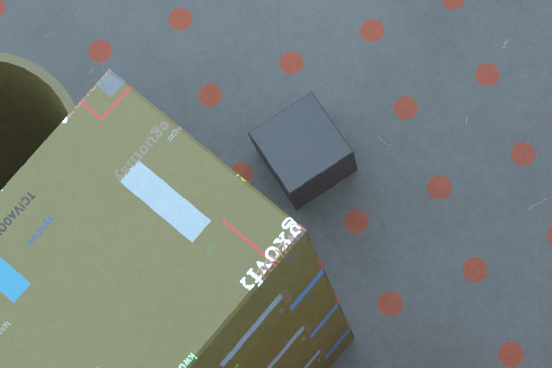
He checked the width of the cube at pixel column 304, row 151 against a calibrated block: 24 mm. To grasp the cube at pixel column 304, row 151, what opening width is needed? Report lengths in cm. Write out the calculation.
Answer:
Real size = 2.4 cm (from the question)
So the width is 2.4 cm.
